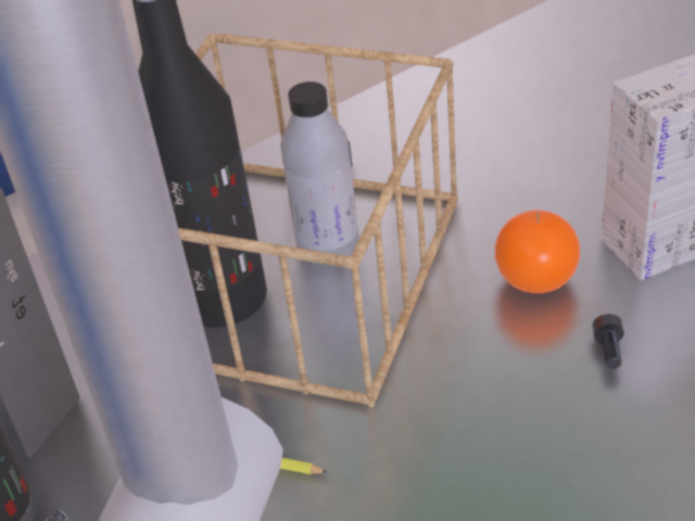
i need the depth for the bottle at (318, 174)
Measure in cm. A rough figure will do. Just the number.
92
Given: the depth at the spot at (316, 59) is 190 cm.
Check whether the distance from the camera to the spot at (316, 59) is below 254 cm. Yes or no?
Yes
